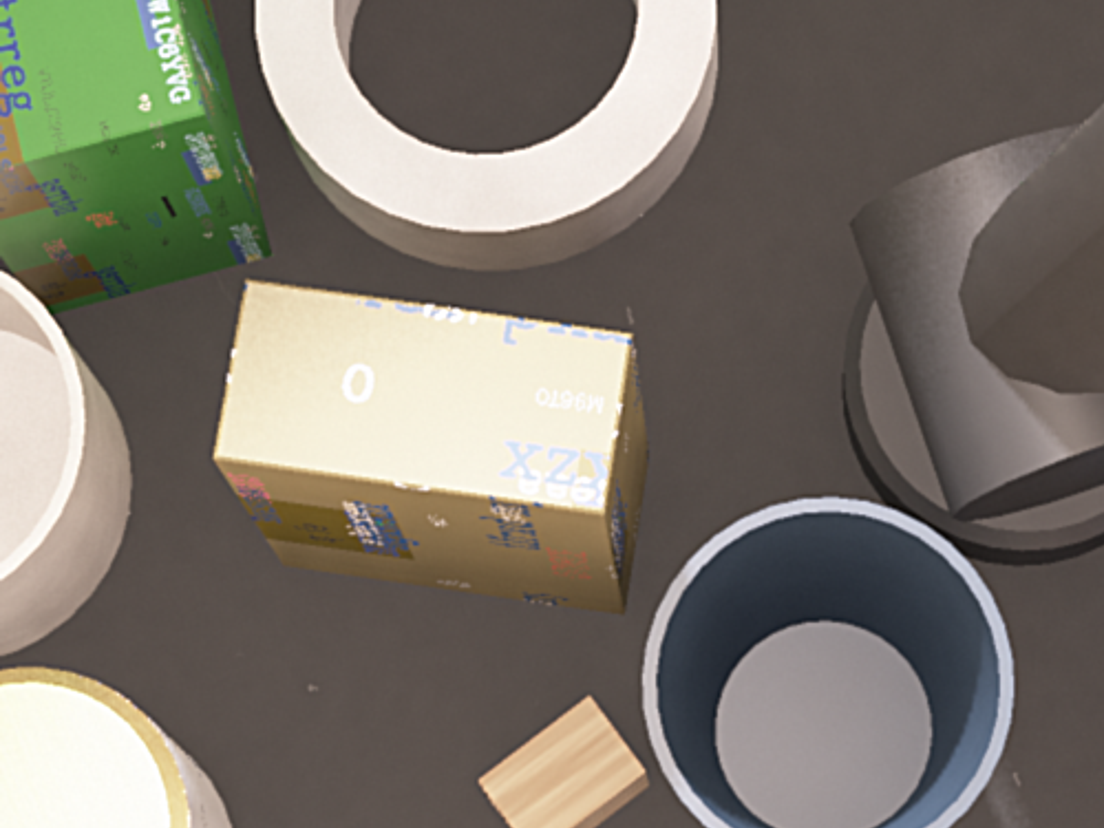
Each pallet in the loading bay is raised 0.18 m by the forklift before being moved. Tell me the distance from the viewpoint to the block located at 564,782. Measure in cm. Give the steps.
Actual size ≈ 3.3 cm
Edge pixels: (508, 825), (620, 740)
Size in the image = √((620 - 508)² + (825 - 740)²) = 141 px
Focal length ≈ 4890 px
Distance = focal length × actual size / size in the image = 4890 × 3.3 / 141 = 114.4 cm
